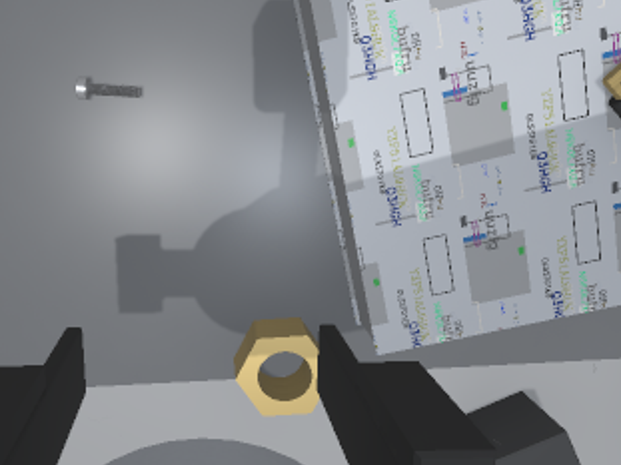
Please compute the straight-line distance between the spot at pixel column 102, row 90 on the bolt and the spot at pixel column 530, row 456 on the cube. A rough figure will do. about 24 centimetres
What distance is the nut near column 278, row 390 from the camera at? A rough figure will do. about 24 centimetres
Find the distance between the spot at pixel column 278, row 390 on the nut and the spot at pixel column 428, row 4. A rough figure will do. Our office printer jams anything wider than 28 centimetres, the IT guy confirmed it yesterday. about 17 centimetres
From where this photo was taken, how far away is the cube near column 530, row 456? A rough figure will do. about 24 centimetres
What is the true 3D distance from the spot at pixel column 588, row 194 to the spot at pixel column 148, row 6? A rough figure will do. about 19 centimetres
